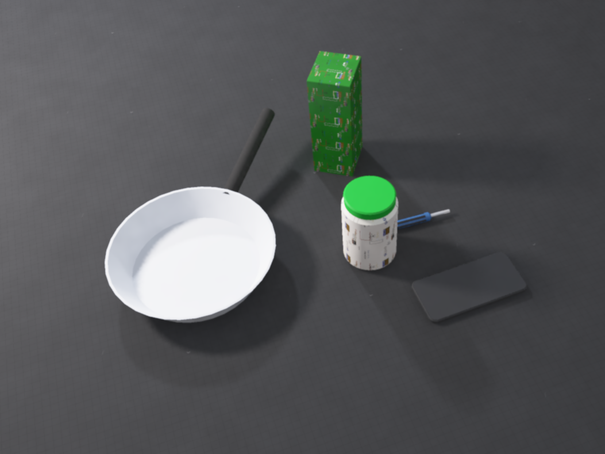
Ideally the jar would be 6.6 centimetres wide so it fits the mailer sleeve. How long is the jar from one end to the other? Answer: 13.8 centimetres
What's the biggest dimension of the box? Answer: 19.7 centimetres
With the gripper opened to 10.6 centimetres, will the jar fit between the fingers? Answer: Yes
